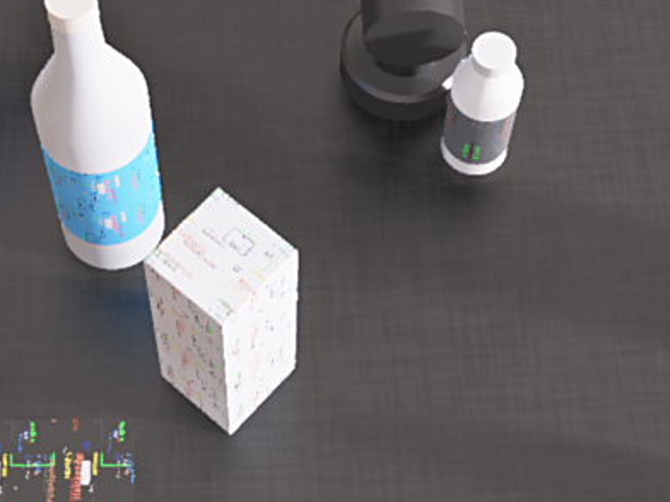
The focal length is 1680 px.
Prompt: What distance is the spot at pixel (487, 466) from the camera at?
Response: 1190mm

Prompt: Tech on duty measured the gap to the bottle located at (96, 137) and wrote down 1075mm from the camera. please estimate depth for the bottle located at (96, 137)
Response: 1075mm

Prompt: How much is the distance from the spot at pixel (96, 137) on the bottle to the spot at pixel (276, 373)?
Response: 224mm

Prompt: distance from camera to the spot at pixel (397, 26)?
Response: 1200mm

